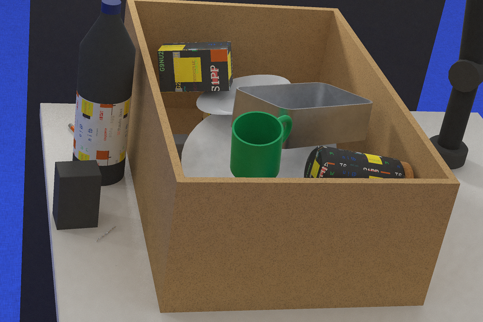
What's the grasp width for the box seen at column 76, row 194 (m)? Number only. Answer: 0.07
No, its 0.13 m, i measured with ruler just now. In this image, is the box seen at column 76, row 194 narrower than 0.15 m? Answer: yep
